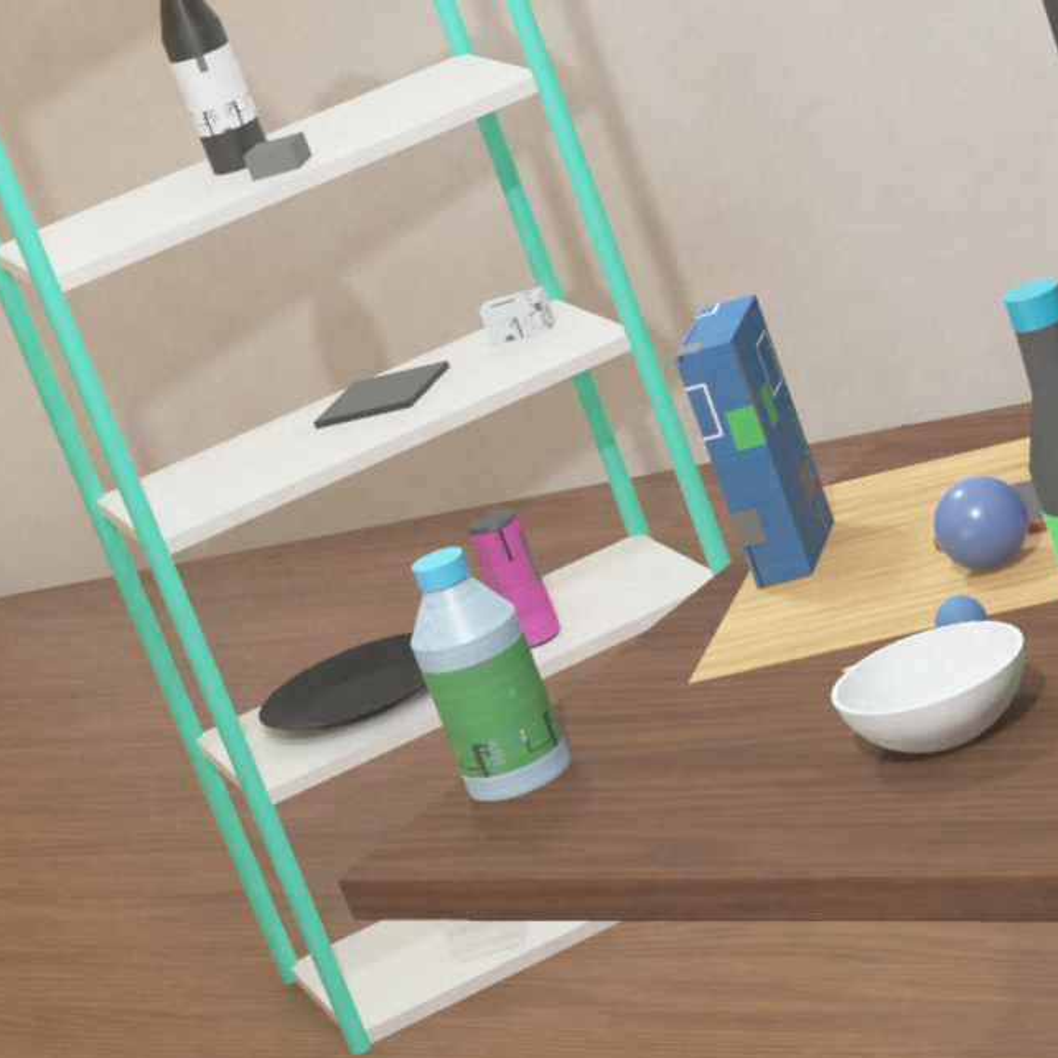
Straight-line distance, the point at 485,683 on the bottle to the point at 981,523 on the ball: 0.31 m.
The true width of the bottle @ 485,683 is 0.06 m.
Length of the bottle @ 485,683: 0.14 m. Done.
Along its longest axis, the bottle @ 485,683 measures 0.14 m.
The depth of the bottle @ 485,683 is 2.2 m.
